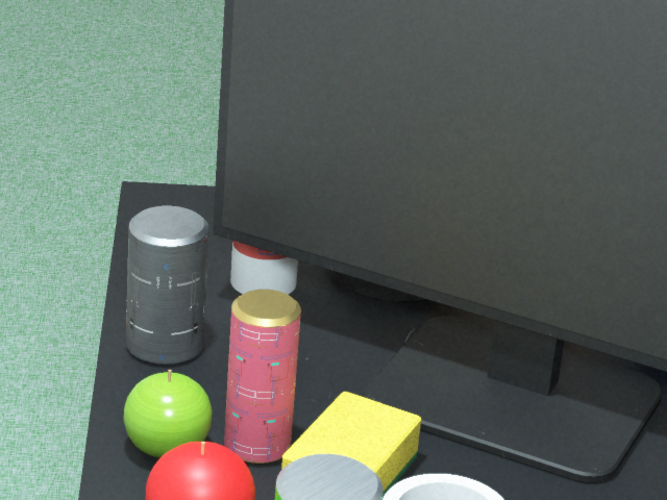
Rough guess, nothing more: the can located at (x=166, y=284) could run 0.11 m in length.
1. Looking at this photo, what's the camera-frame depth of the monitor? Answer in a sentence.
The depth is 1.64 m.
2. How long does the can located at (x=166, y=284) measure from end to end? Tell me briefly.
Maybe 0.13 m.
